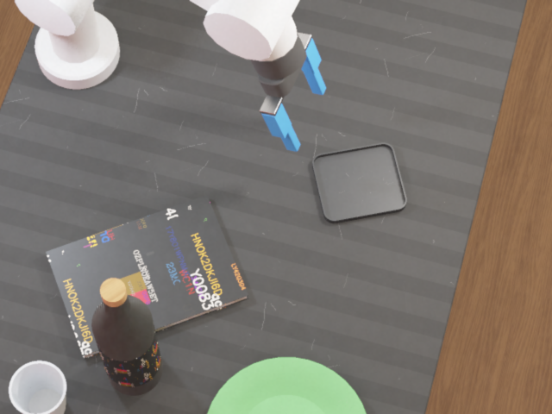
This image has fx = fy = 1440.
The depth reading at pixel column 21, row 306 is 1.99 m.
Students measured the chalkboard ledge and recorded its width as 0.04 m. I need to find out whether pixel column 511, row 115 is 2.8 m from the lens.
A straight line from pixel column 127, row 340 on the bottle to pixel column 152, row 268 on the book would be 0.26 m long.
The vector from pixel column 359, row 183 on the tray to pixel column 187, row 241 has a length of 0.26 m.
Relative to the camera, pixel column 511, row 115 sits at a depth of 2.92 m.
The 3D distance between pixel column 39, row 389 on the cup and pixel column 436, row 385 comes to 0.98 m.
